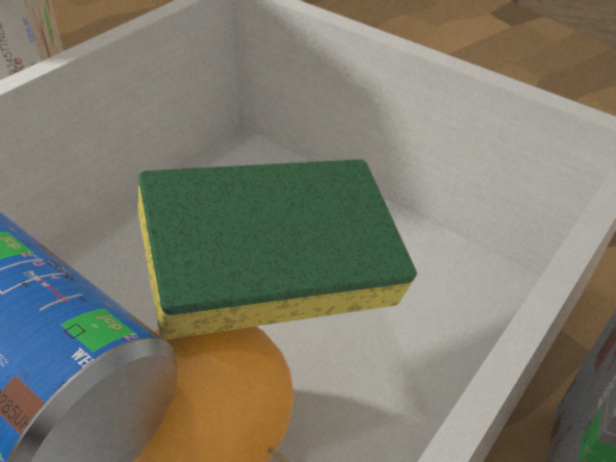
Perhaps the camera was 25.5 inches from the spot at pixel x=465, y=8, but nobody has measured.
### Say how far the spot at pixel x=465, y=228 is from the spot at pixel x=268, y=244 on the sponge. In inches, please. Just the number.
7.7

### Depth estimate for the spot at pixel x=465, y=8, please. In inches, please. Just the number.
27.1

